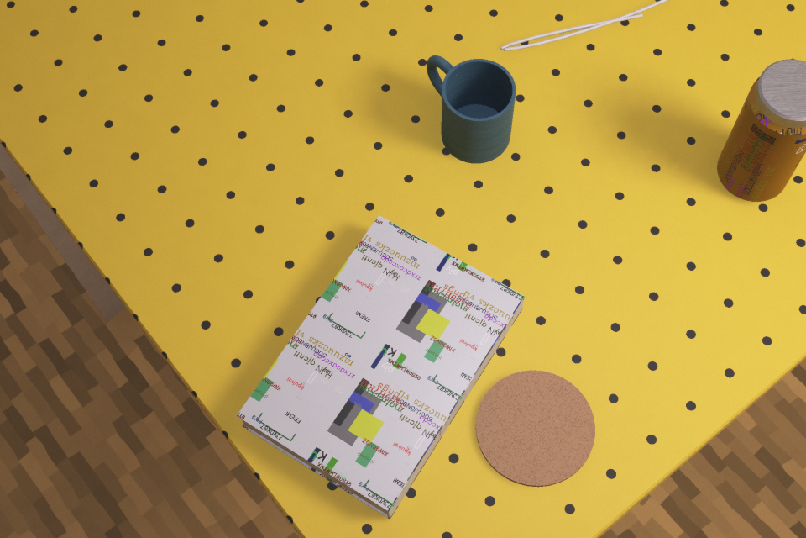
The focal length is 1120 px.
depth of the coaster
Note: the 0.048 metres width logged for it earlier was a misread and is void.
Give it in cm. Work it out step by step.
Actual size ≈ 10.1 cm
Edge pixels: (476, 428), (594, 428)
Size in the image = 594 − 476 = 118 px
Depth = focal length × actual size / size in the image = 1120 × 10.1 / 118 = 95.9 cm
